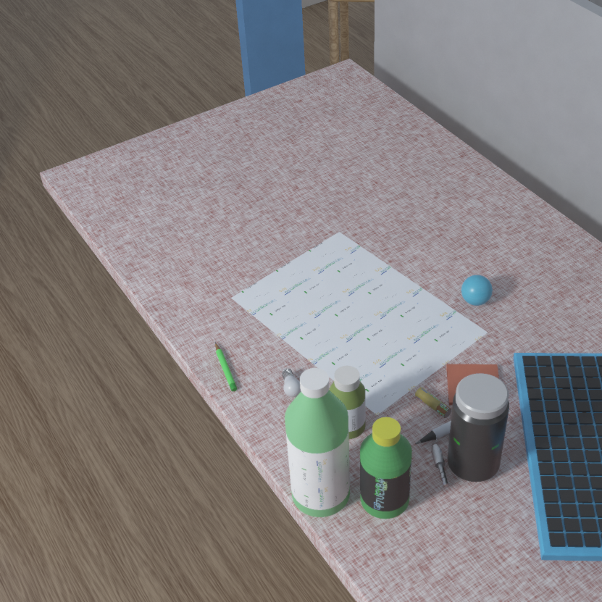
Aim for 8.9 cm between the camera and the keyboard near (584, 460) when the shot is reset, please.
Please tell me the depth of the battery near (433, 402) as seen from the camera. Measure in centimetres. 119.1 cm
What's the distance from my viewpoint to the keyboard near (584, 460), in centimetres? 111.2 cm
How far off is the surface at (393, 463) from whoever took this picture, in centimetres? 102.4 cm
